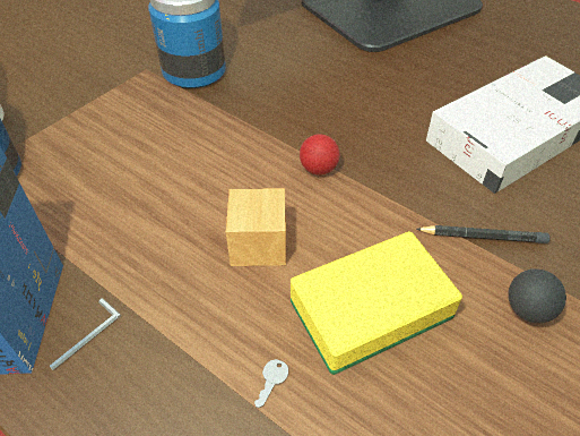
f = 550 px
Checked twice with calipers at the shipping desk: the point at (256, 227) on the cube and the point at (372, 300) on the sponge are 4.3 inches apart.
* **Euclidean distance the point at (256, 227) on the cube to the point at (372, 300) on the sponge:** 4.3 inches
